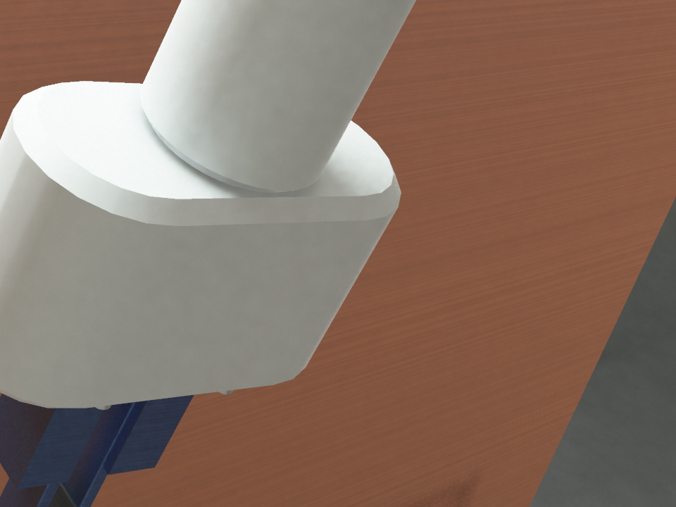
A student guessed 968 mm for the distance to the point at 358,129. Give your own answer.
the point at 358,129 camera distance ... 383 mm.
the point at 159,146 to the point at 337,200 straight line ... 41 mm.
